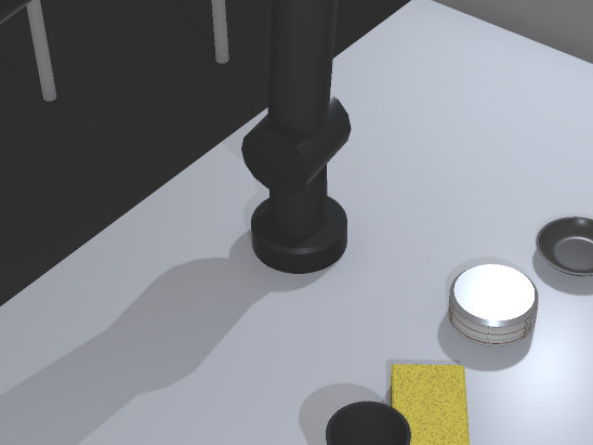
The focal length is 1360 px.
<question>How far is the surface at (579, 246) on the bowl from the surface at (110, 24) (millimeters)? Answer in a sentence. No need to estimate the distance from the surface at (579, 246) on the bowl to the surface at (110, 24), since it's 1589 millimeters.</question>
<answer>In the real scene, the surface at (579, 246) on the bowl and the surface at (110, 24) are separated by 1589 millimeters, point to point.</answer>
